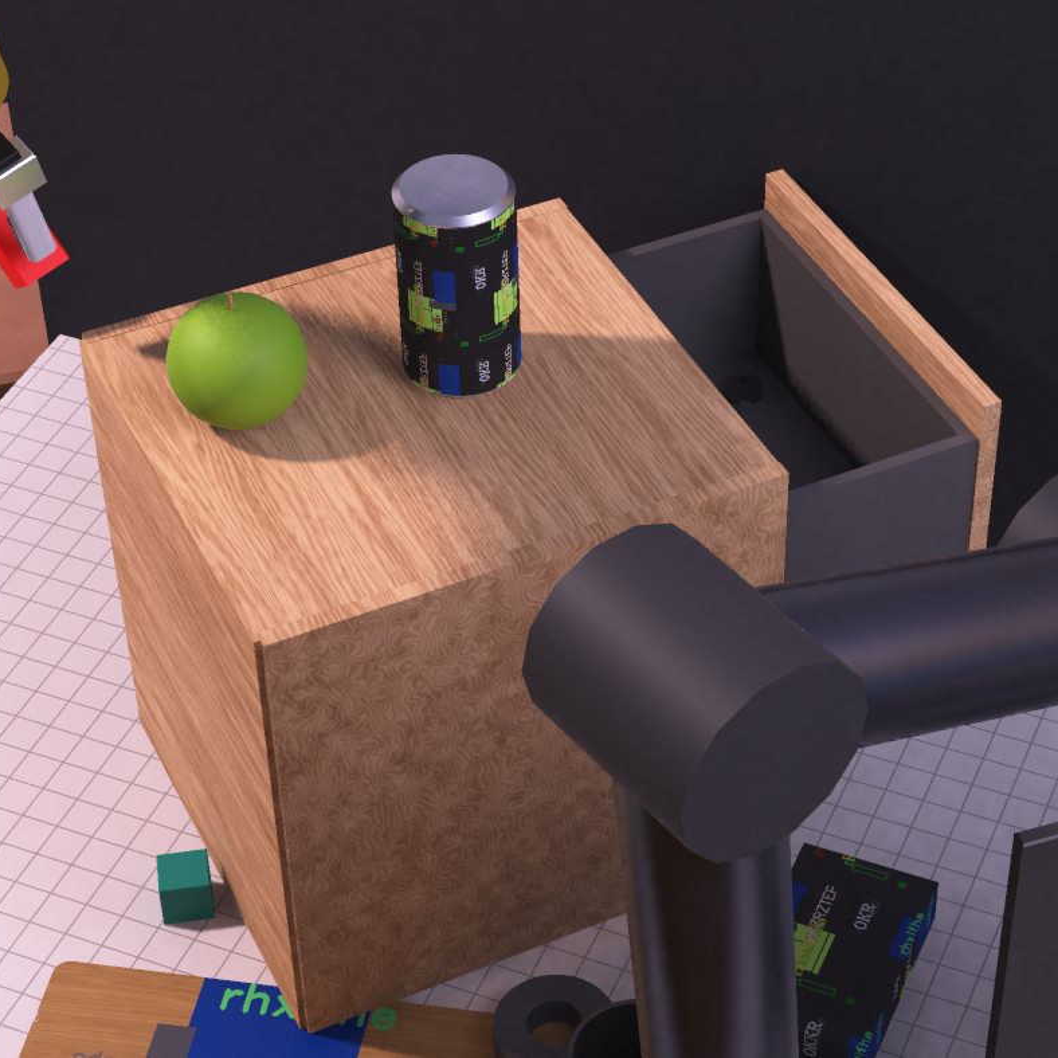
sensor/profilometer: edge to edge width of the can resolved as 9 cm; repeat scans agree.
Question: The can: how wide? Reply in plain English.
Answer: 9 cm

